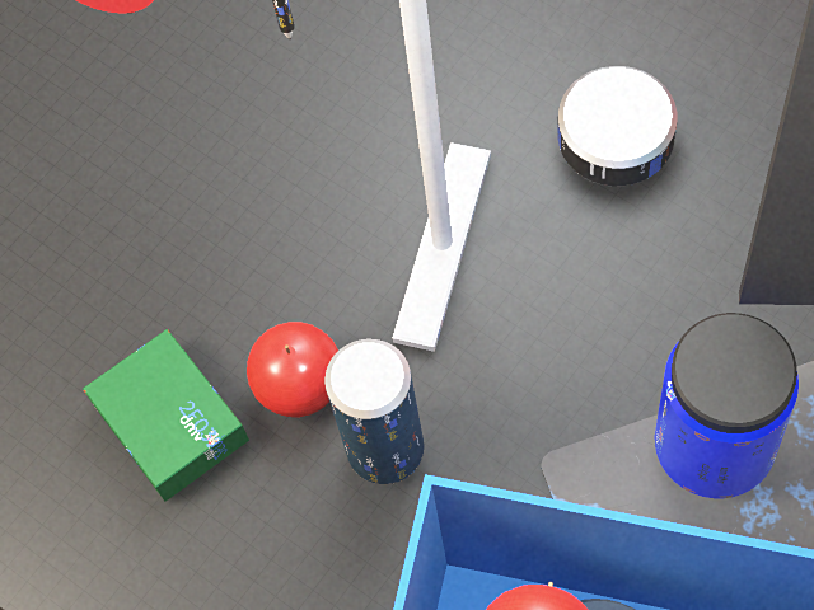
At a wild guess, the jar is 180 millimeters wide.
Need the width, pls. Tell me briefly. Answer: Looks like 77 millimeters.
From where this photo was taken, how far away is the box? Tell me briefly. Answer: Roughly 1165 millimeters from the viewpoint.
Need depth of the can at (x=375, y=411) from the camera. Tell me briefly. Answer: Around 1046 millimeters.
